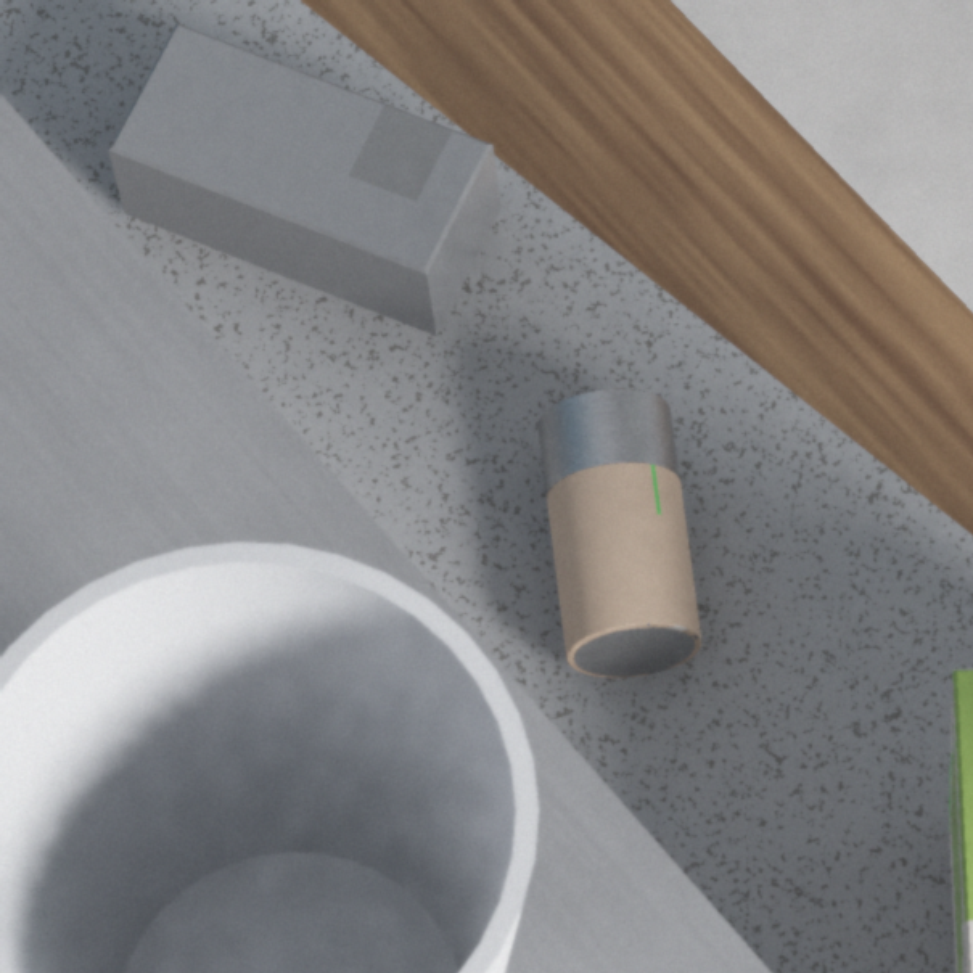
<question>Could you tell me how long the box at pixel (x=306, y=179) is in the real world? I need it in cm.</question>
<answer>7.4 centimeters</answer>
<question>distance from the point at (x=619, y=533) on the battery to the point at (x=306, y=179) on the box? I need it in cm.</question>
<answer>9.7 centimeters</answer>
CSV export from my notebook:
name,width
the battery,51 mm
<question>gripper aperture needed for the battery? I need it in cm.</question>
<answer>5.1 centimeters</answer>
